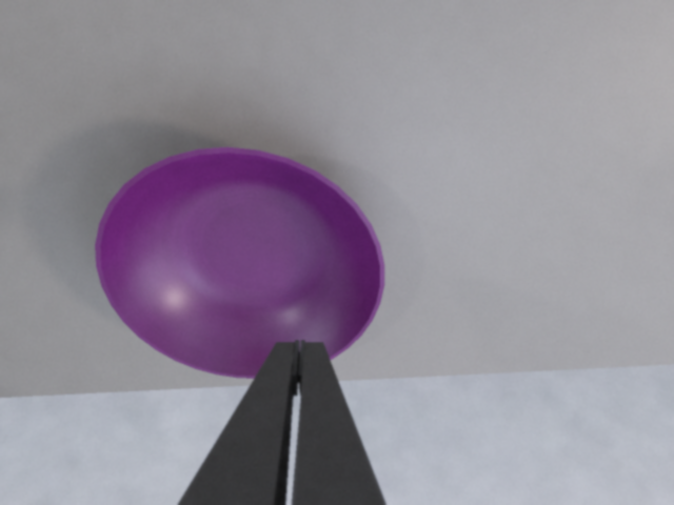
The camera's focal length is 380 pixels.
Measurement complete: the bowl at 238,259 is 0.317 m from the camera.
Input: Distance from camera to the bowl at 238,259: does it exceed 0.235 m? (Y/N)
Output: Y
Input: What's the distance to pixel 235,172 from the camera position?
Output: 0.261 m
